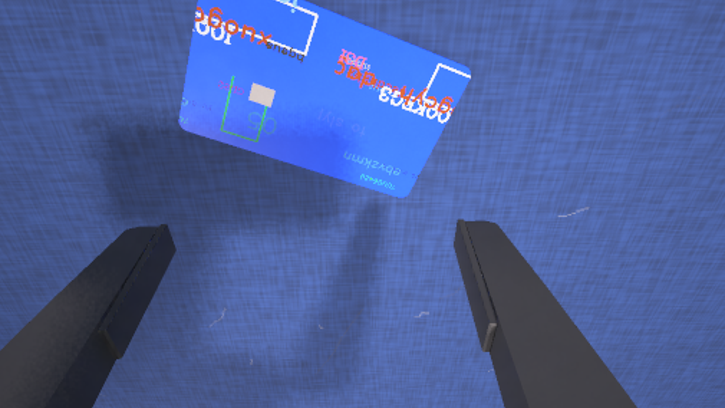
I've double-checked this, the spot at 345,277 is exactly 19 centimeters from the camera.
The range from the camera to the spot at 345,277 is 19 centimeters.
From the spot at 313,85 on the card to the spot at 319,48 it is 1.2 centimeters.
